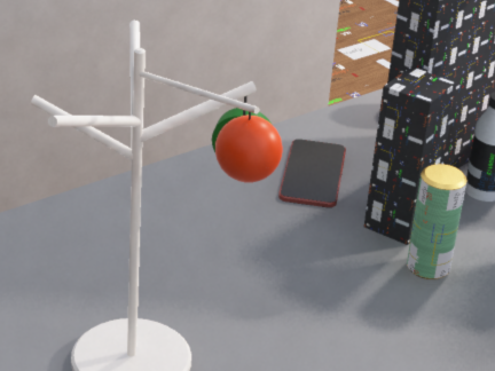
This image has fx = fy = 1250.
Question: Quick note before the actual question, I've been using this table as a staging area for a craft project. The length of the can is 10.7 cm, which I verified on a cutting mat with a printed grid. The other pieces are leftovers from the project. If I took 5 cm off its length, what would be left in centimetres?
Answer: 5.7 cm

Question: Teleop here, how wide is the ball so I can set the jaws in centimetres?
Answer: About 4.2 cm

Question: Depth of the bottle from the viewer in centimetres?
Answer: About 123.6 cm

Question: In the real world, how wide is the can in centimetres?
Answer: About 3.9 cm

